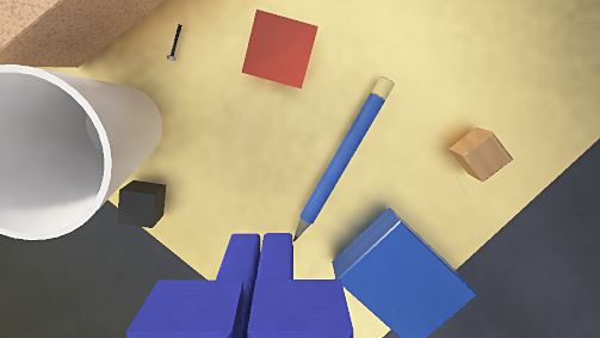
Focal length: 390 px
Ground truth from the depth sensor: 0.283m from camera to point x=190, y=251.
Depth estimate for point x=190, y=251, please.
0.283m
